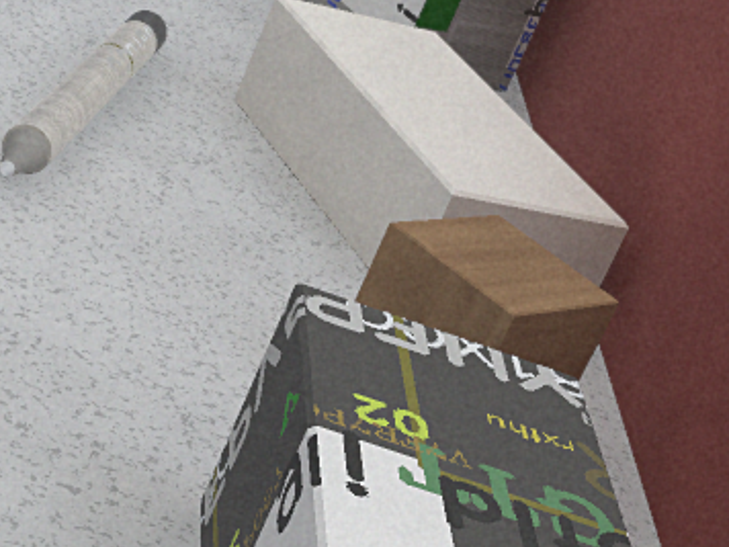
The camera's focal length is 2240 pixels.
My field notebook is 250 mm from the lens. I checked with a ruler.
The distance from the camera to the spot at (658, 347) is 413 mm.
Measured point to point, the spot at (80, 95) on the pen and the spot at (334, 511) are 188 mm apart.
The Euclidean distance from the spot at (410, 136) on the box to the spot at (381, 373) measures 138 mm.
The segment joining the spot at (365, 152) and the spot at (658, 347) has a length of 70 mm.
